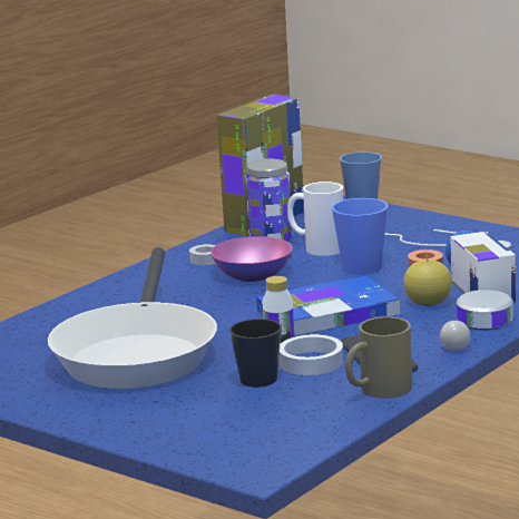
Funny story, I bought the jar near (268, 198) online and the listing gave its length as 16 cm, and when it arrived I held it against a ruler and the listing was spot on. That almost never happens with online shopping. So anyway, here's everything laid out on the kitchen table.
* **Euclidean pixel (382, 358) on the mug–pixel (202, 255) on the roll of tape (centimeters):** 78
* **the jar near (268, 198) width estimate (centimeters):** 9
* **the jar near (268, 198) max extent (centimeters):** 16
